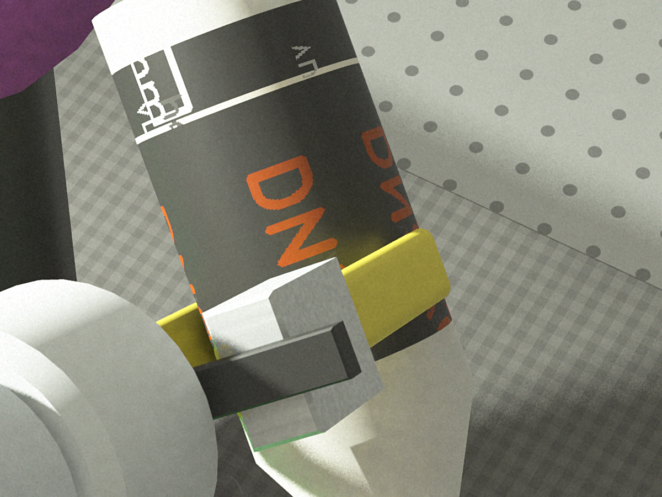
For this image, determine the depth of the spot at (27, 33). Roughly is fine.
~20 inches.
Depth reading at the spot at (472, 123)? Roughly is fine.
~71 inches.
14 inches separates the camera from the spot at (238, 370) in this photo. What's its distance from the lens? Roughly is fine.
14 inches.
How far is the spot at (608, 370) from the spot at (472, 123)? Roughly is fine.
~37 inches.
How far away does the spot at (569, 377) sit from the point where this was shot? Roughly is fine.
~36 inches.
